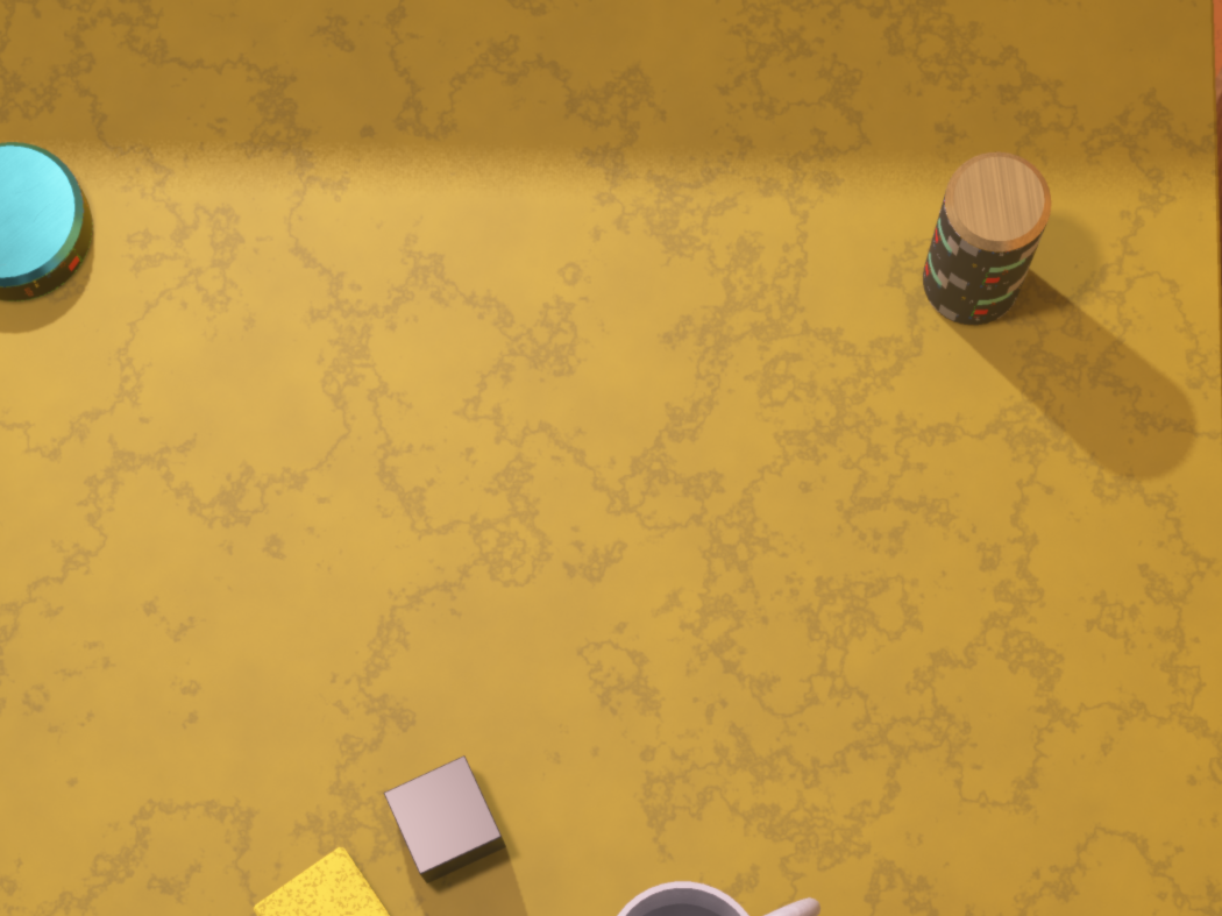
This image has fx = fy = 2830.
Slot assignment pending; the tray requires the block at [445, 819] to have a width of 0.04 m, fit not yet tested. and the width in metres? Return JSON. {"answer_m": 0.05}
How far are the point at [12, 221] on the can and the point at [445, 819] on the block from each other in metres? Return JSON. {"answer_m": 0.41}
